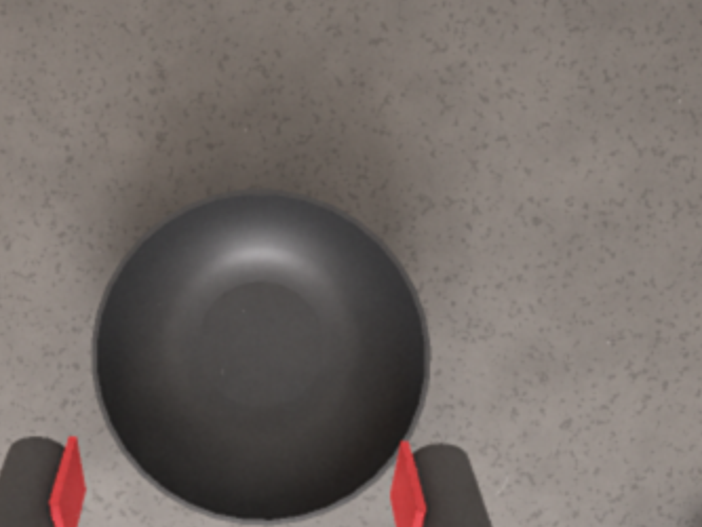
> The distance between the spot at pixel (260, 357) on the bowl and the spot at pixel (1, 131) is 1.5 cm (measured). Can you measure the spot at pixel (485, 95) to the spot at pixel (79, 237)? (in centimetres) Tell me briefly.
Roughly 26.2 cm.
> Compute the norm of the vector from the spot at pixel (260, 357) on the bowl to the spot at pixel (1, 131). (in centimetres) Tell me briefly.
1.5 cm can't be right. It looks like about 21.4 cm.
